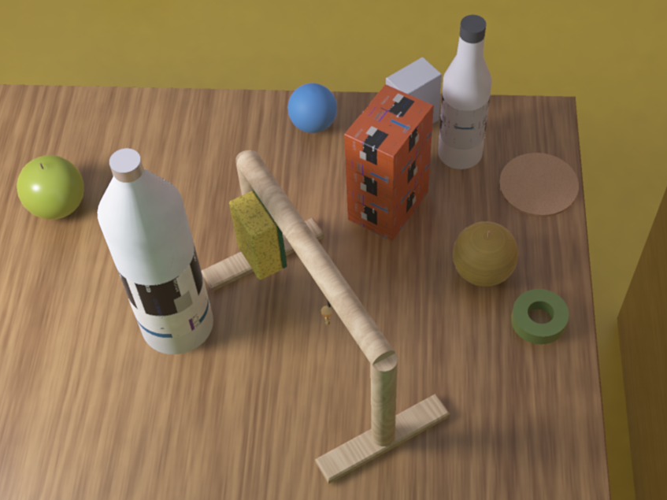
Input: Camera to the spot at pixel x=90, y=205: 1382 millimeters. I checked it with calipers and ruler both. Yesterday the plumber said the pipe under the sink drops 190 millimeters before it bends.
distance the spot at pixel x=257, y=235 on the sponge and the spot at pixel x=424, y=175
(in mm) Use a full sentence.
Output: The segment joining the spot at pixel x=257, y=235 on the sponge and the spot at pixel x=424, y=175 has a length of 276 millimeters.
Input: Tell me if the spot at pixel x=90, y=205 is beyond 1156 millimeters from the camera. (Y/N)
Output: Y.
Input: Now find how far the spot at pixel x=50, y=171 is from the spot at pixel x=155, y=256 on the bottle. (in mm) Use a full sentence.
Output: The spot at pixel x=155, y=256 on the bottle and the spot at pixel x=50, y=171 are 311 millimeters apart.
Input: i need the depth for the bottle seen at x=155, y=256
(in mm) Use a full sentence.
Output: The distance between the lens and the bottle seen at x=155, y=256 is 1082 millimeters.
